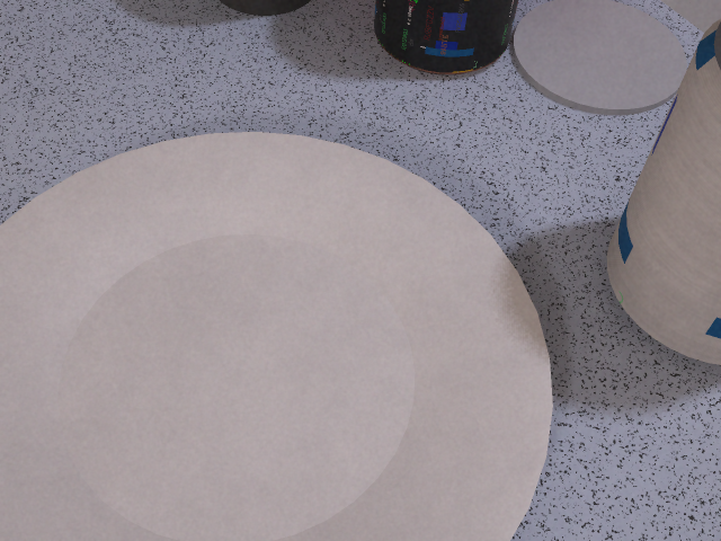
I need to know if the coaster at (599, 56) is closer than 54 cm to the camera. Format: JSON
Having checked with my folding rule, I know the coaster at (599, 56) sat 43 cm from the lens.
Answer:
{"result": true}
